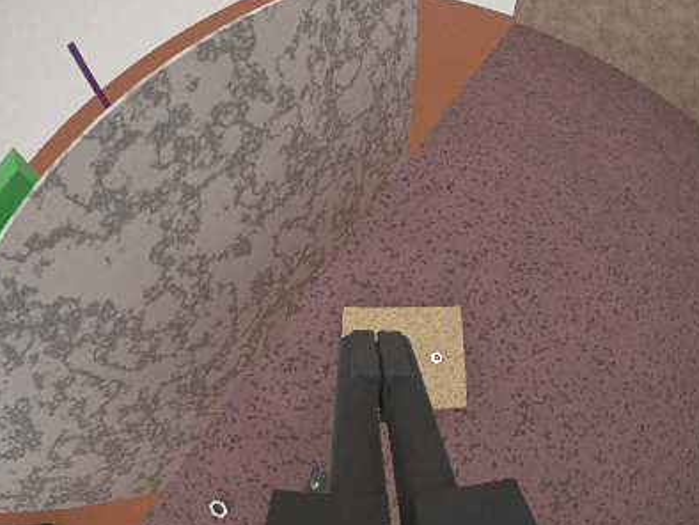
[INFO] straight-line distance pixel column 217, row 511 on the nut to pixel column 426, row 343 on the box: 0.29m.
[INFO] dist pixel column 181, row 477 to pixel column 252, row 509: 0.09m.
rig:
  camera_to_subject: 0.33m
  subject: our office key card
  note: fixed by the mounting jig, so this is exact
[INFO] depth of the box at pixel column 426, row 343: 0.3m.
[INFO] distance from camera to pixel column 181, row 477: 0.27m.
